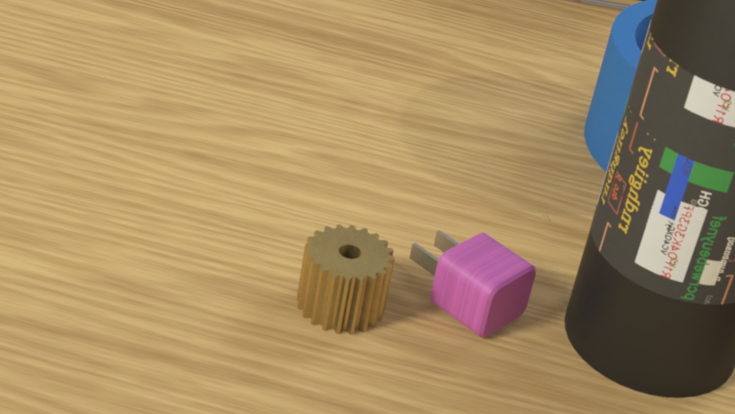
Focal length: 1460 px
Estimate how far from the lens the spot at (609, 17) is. Depth: 69.9 cm.
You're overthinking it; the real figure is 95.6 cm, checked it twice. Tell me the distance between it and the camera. Depth: 95.6 cm.
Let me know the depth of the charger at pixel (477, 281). Depth: 65.6 cm.
